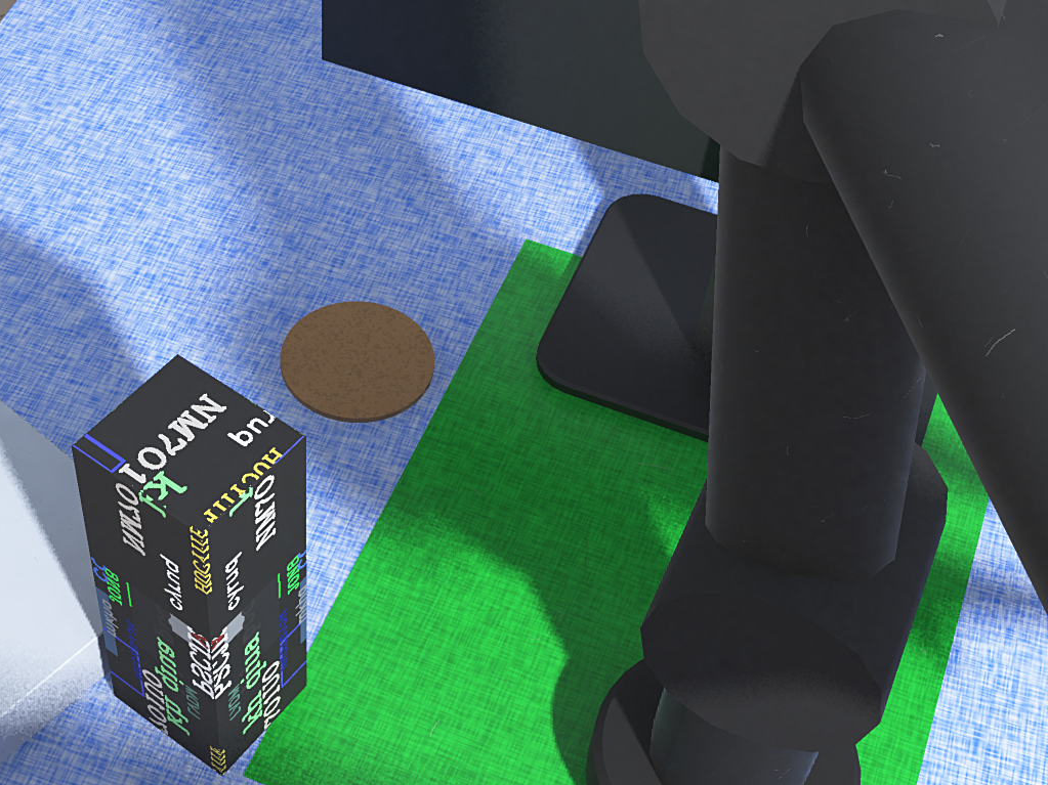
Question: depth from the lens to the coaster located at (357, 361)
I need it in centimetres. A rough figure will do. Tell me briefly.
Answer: Looks like 101 centimetres.

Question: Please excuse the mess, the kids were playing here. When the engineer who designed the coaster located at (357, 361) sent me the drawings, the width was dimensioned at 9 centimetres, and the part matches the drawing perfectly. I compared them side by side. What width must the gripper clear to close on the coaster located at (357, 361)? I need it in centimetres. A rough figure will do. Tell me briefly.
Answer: 9 centimetres wide.

